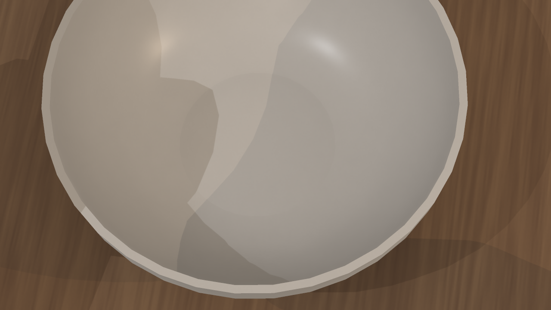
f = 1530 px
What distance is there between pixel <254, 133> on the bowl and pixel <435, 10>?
Roughly 8.9 centimetres.
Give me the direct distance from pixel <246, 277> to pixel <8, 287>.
Roughly 9.4 centimetres.
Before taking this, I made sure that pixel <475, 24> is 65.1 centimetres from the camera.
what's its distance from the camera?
65.1 centimetres.
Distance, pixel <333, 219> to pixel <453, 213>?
Roughly 4.9 centimetres.
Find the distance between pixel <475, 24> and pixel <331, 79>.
Roughly 6.8 centimetres.
